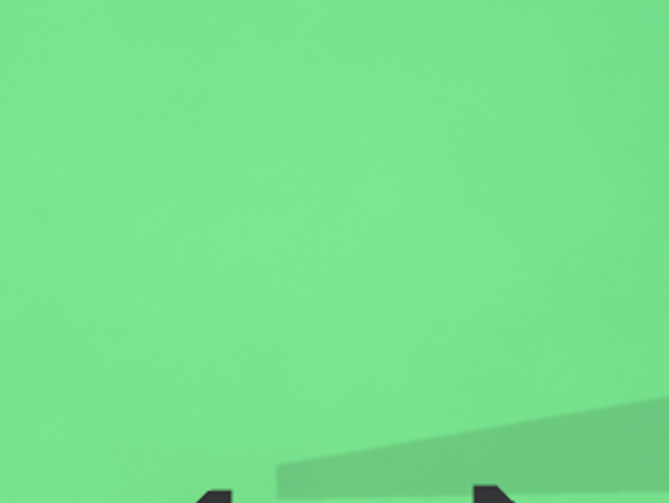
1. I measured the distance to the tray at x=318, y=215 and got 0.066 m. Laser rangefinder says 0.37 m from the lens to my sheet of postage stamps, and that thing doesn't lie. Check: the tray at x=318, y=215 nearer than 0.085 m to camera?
yes
